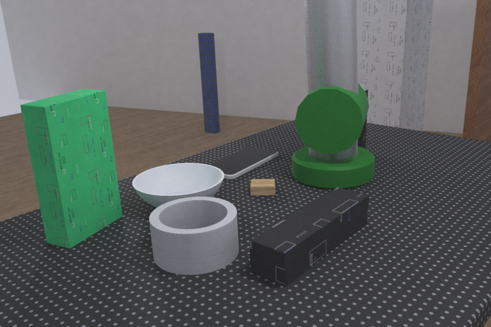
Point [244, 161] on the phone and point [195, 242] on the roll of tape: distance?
around 34.1 cm
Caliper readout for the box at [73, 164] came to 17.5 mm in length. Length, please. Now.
Roughly 17.5 cm. The 17.5 mm figure must have the wrong number or unit.
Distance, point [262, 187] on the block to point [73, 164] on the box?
around 26.3 cm
